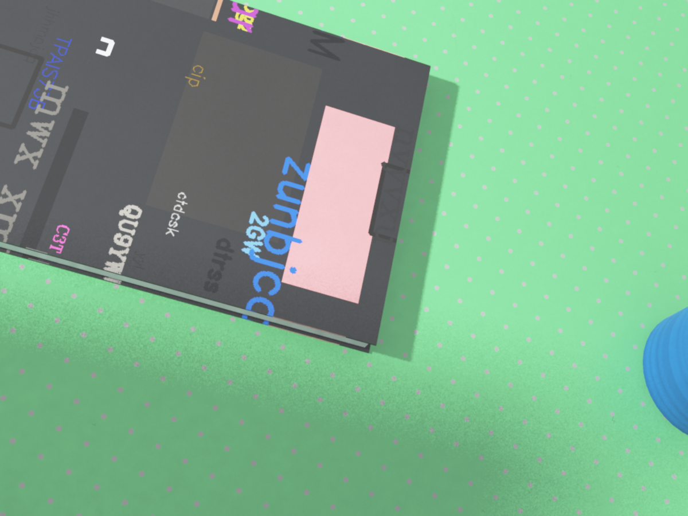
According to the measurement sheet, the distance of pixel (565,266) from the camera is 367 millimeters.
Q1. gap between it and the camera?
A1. 367 millimeters

